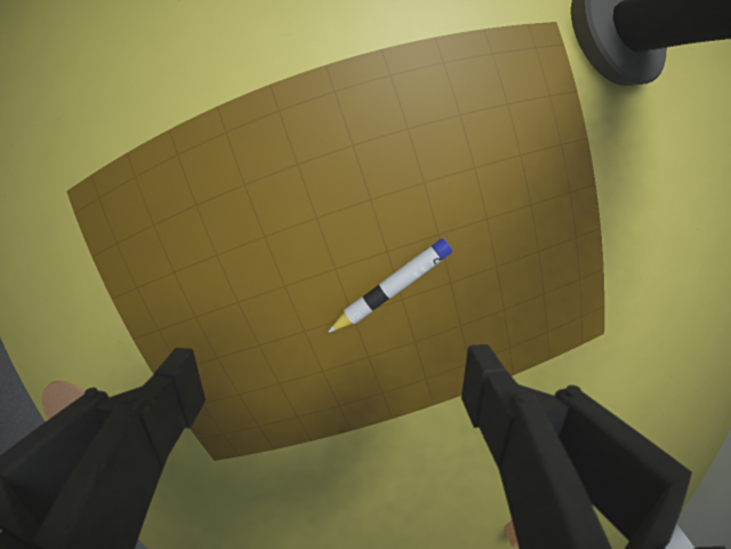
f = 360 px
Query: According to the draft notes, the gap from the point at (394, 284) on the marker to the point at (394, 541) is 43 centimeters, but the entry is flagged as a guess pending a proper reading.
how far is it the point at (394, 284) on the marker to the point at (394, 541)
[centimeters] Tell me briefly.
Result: ~33.3 centimetres
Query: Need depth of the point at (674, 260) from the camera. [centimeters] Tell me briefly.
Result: 25.8 centimetres from the camera.
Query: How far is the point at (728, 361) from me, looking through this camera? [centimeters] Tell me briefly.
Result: 32.7 centimetres from the camera.
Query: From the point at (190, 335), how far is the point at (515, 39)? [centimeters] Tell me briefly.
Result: Estimated: 30.6 centimetres.
